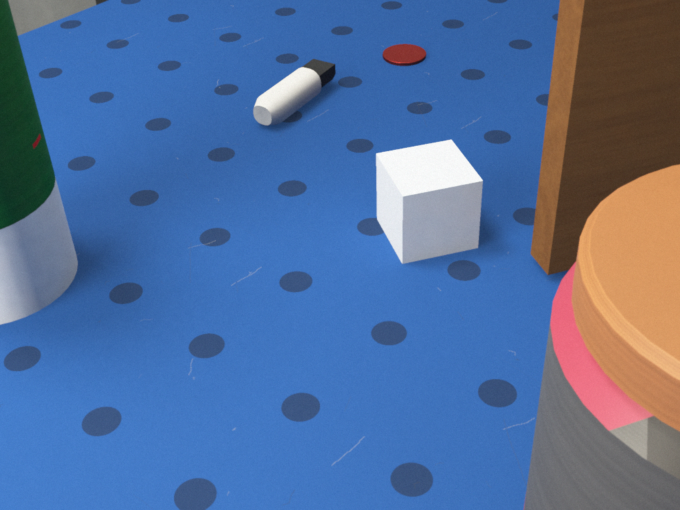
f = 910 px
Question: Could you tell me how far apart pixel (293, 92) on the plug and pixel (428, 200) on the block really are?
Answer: 0.132 m

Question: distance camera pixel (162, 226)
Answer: 0.385 m

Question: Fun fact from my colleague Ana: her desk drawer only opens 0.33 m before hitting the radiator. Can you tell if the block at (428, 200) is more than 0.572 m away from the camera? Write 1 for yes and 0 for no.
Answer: 0

